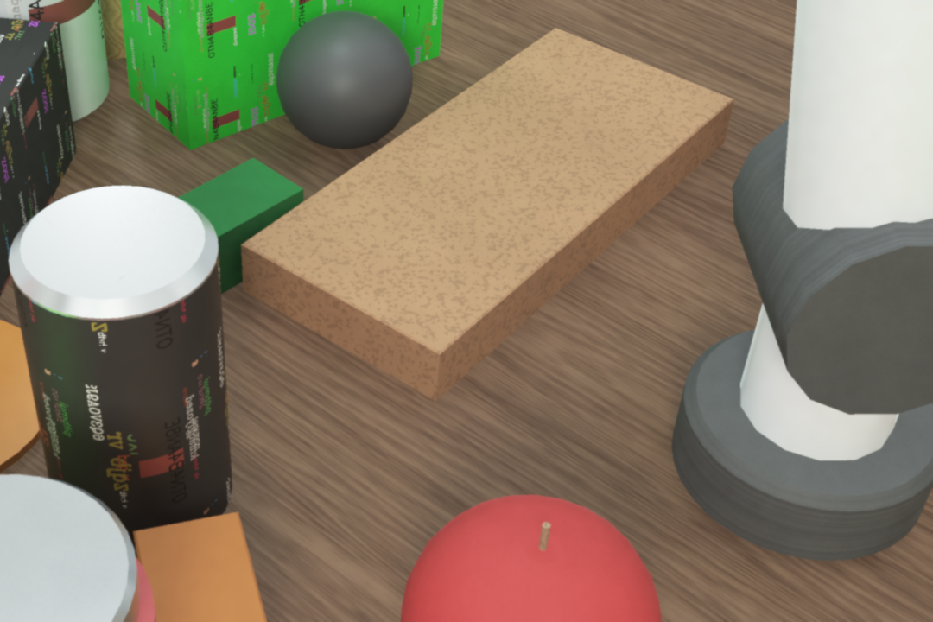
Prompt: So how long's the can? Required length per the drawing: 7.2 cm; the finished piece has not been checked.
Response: ~11.9 cm

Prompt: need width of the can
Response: ~6.3 cm

